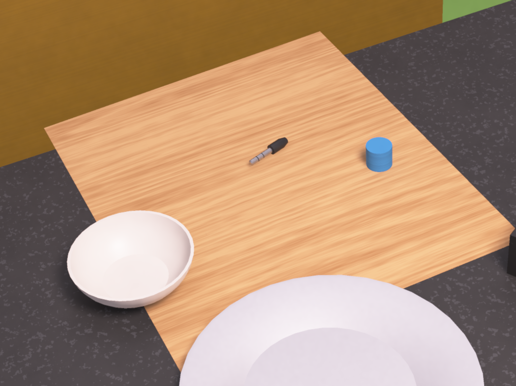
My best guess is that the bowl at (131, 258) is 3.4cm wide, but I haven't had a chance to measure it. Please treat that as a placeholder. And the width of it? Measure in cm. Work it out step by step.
Distance from the camera ≈ 112.6 cm
Opposite edges: (67, 259), (192, 259)
Size in the image = 192 - 67 = 125 px
Focal length ≈ 1170 px
Actual size = distance from the camera · size in the image / focal length = 112.6 · 125 / 1170 = 12.0 cm
